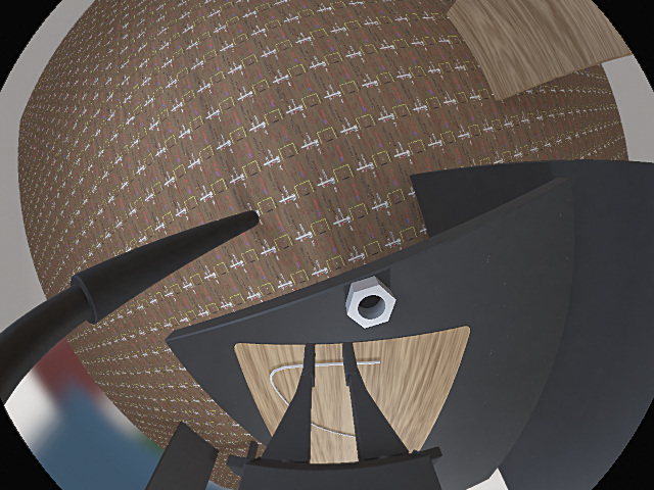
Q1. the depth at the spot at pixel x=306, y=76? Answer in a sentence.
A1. In camera coordinates, the spot at pixel x=306, y=76 has a depth of 92.9 centimeters.

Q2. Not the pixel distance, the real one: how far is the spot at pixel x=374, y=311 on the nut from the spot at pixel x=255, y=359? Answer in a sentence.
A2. The 3D distance between the spot at pixel x=374, y=311 on the nut and the spot at pixel x=255, y=359 comes to 14.7 centimeters.

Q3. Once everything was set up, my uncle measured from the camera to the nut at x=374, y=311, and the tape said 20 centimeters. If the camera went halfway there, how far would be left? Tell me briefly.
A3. Going by the figure you gave, it's 10 centimeters.

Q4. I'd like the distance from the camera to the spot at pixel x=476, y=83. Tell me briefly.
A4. The depth of the spot at pixel x=476, y=83 is 89.5 centimeters.

